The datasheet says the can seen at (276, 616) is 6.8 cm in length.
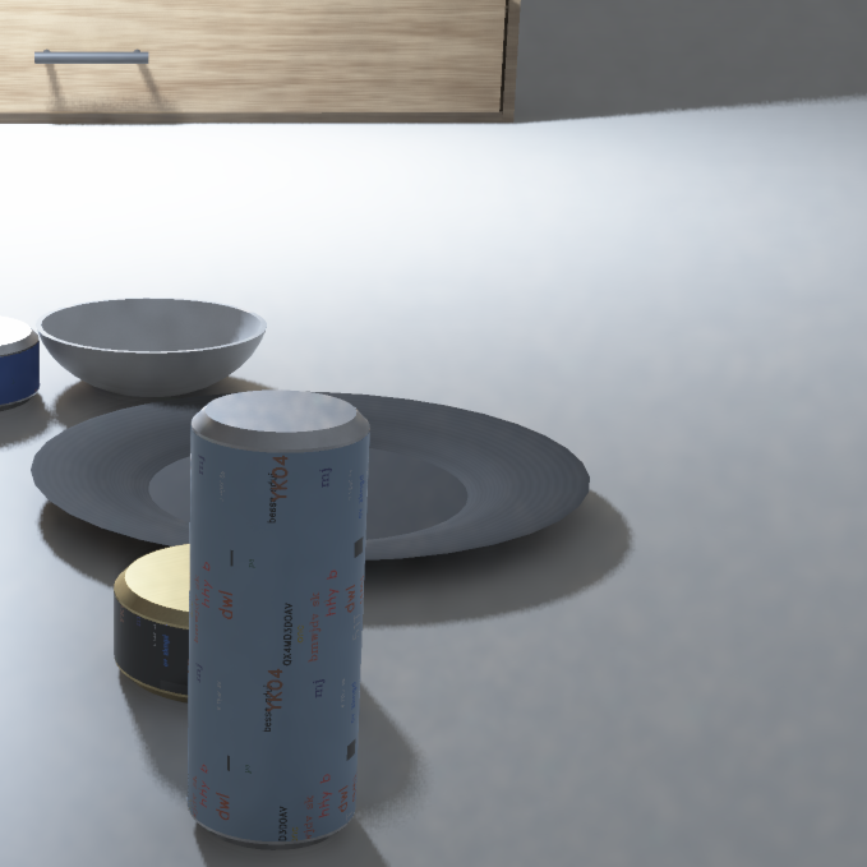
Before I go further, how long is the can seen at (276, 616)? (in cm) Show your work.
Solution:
Actual span ≈ 6.8 cm (given)
No estimate is needed, so the answer is 6.8 cm.
